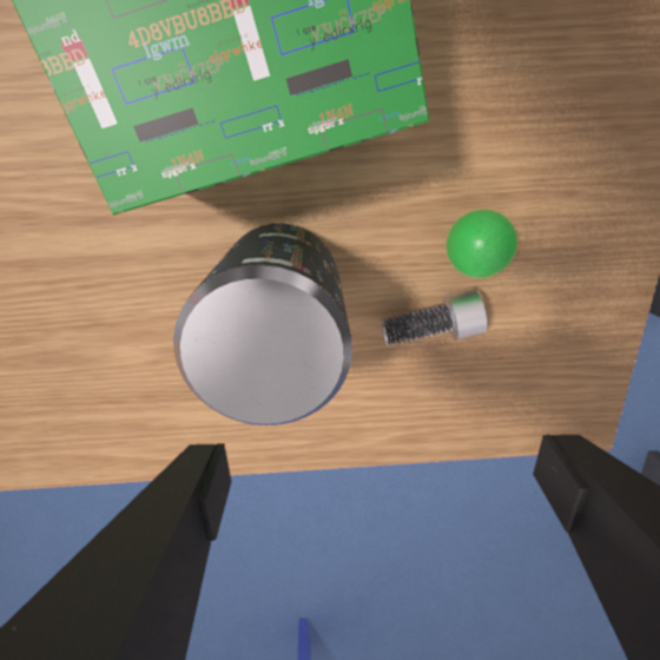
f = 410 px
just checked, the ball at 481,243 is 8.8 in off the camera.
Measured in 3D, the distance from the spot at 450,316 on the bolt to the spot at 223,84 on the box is 6.9 in.
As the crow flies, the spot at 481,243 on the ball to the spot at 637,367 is 53.8 in.
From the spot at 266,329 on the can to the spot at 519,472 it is 59.4 in.
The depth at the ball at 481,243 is 8.8 in.
